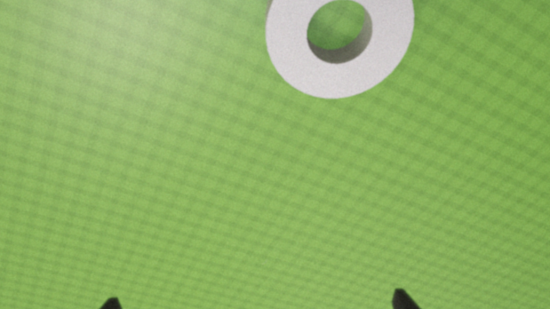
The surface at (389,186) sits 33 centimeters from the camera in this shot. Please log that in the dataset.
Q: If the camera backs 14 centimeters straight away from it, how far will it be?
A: 47 centimeters.
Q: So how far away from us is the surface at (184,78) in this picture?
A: Approximately 26.6 centimeters.
